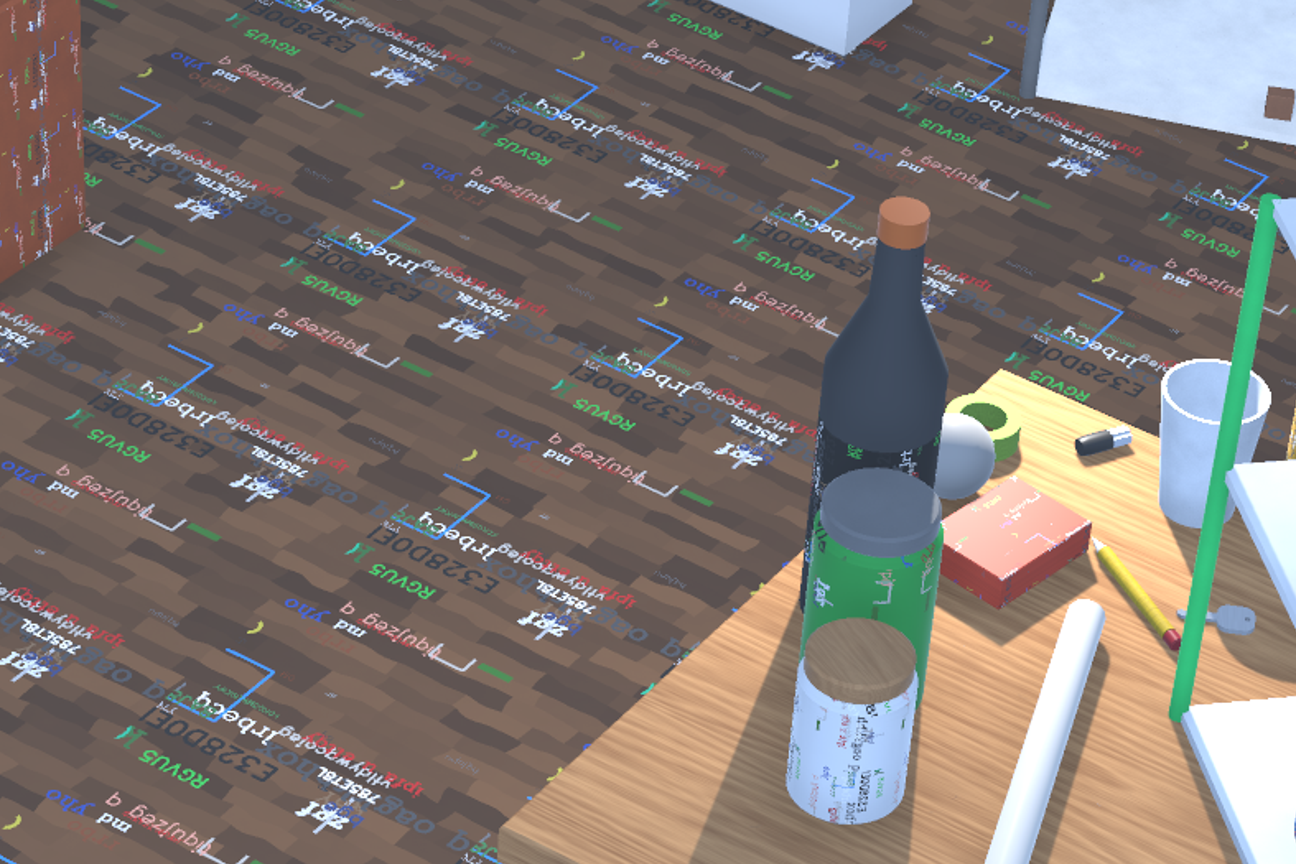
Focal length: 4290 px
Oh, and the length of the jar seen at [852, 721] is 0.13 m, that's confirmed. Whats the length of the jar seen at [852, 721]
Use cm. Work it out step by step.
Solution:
True size ≈ 13.0 cm (given)
No estimate is needed, so the answer is 13.0 cm.
